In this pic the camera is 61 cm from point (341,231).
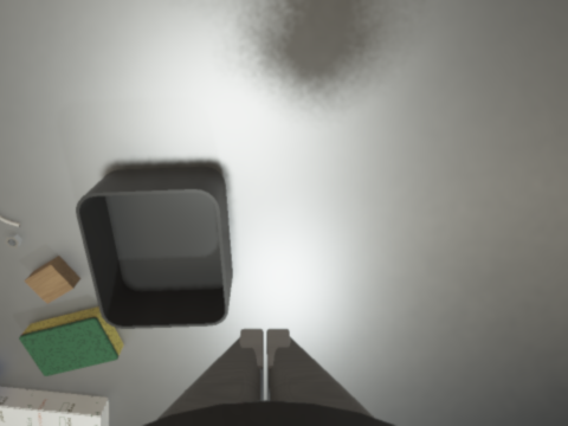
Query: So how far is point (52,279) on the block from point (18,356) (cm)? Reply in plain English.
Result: Straight line: 20.3 centimetres.
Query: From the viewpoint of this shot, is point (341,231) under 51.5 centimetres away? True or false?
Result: False
